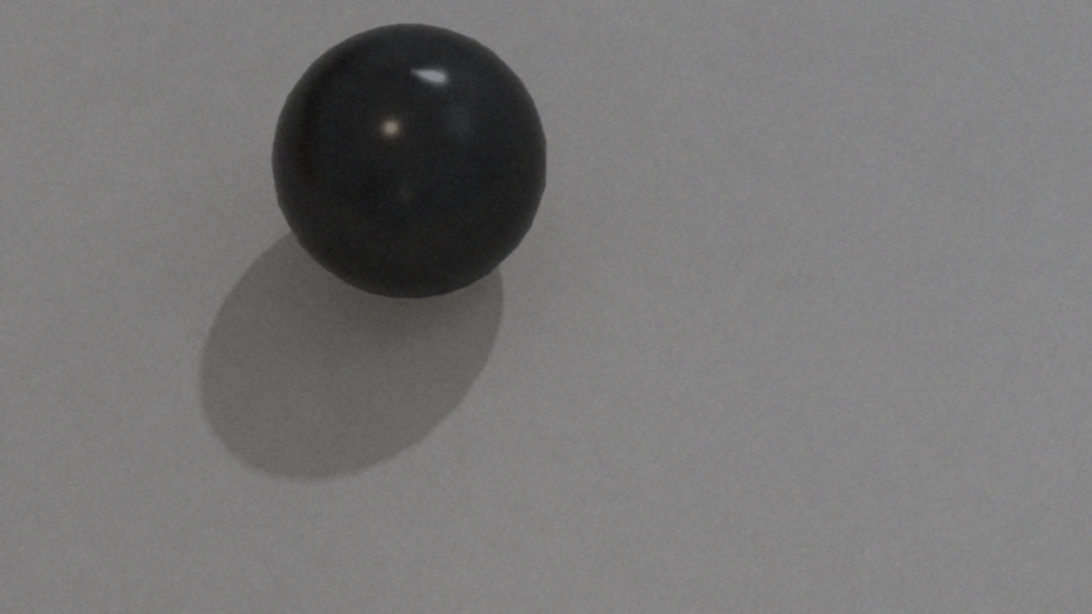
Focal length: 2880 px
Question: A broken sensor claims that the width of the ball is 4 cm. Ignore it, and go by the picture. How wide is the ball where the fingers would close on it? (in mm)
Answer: 39

